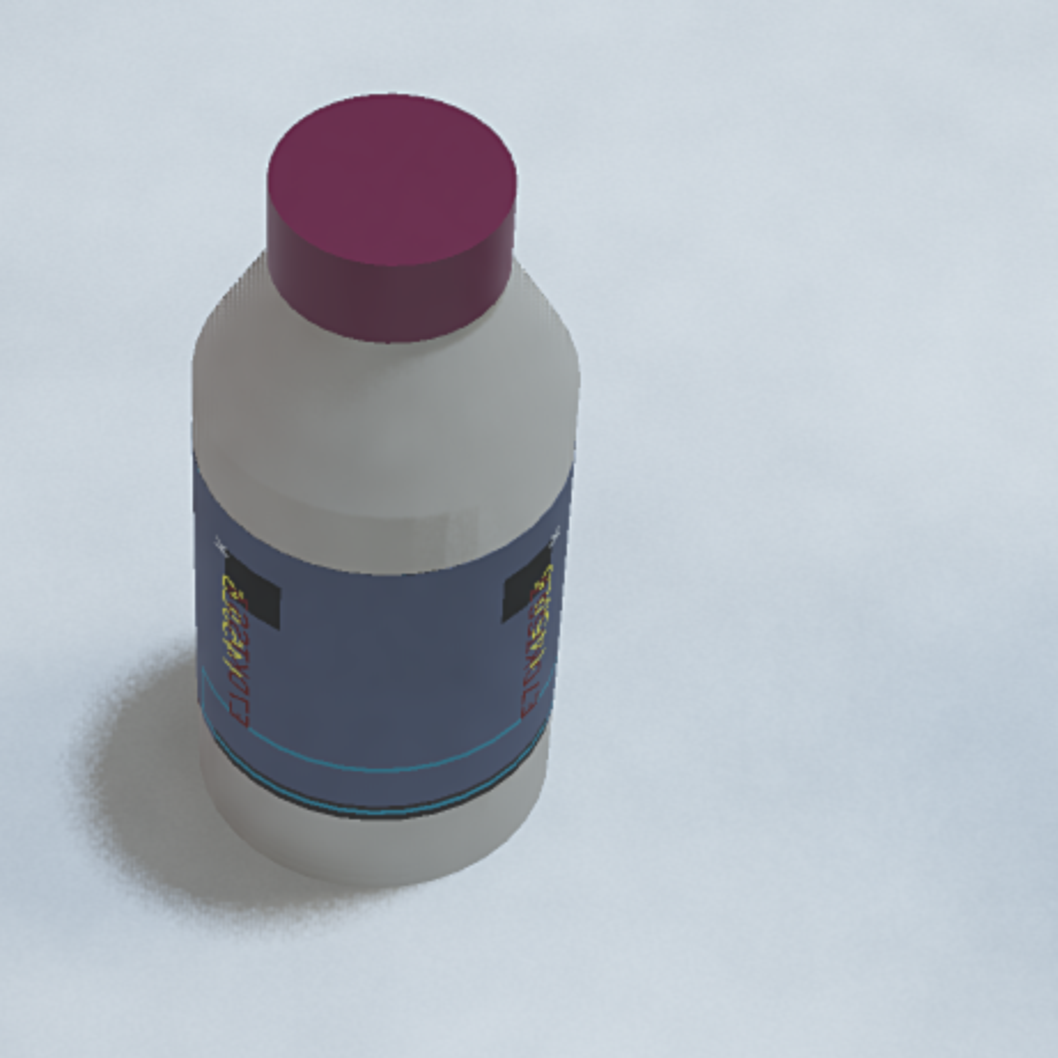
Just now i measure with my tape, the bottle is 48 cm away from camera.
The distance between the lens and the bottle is 48 cm.
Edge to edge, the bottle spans 5 cm.
